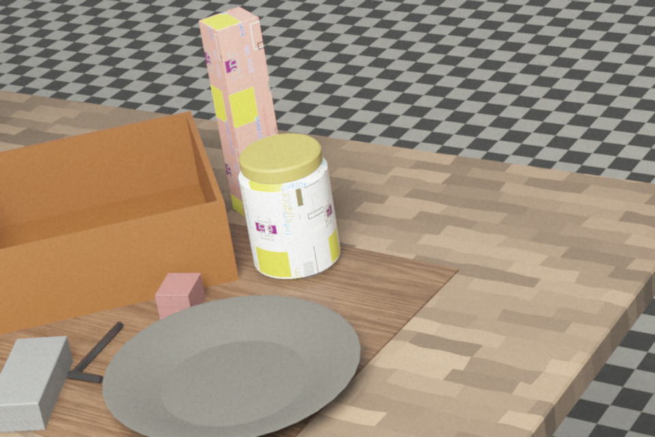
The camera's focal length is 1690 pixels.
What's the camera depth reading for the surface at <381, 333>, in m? Seen from the camera, the surface at <381, 333> lies at a depth of 1.44 metres.
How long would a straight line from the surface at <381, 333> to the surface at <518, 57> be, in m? Going straight from the surface at <381, 333> to the surface at <518, 57> covers 2.2 metres.
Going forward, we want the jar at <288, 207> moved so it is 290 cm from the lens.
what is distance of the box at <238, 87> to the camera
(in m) The range from the camera to the box at <238, 87> is 1.59 metres.
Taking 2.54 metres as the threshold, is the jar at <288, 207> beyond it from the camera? No.
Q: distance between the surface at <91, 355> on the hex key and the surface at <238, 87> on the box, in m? Straight-line distance, the surface at <91, 355> on the hex key to the surface at <238, 87> on the box: 0.3 metres.
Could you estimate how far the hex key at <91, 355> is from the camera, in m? The camera is separated from the hex key at <91, 355> by 1.46 metres.
